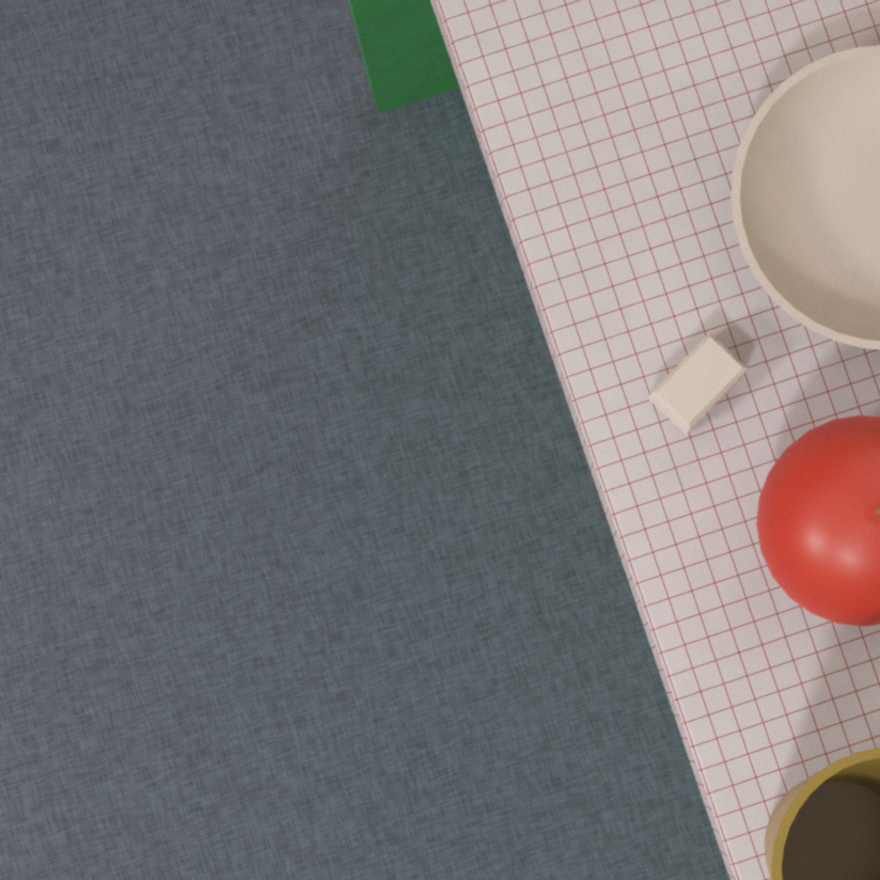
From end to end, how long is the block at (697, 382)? ~3 centimetres
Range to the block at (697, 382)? ~67.2 centimetres
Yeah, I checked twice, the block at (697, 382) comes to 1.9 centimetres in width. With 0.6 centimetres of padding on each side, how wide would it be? 3.1 centimetres
